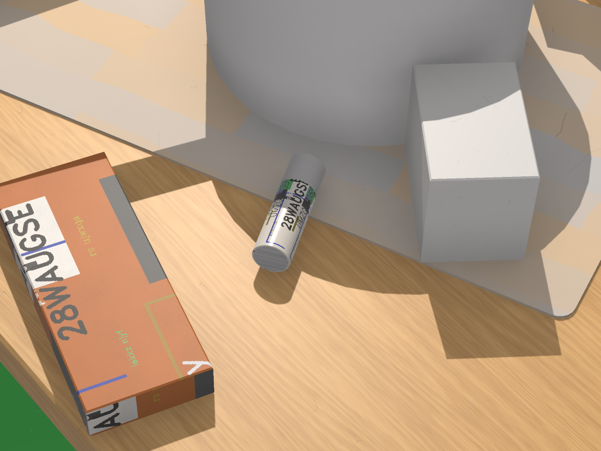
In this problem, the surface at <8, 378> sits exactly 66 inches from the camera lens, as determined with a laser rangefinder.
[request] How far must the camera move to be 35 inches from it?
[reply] 31 inches
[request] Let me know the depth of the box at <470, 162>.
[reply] 30 inches
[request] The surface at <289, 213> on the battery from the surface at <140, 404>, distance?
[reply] 5.3 inches
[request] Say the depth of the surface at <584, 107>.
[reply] 34.6 inches
